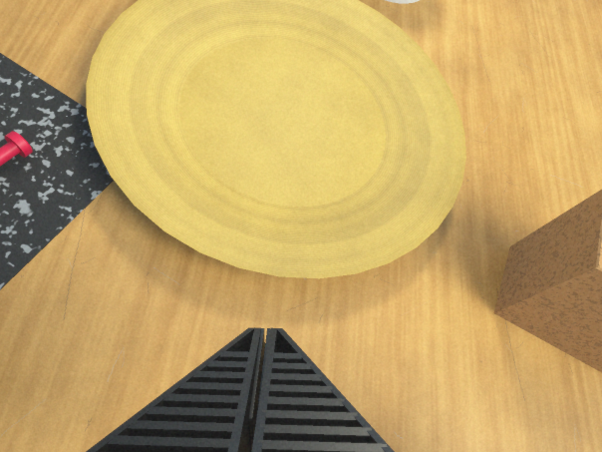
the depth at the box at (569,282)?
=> The camera sees the box at (569,282) at a depth of 23.8 cm.
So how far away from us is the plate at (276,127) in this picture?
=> The camera depth at the plate at (276,127) is 31.4 cm.
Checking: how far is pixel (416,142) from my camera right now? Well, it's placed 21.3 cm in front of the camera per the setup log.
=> Relative to the camera, pixel (416,142) sits at a depth of 21.3 cm.
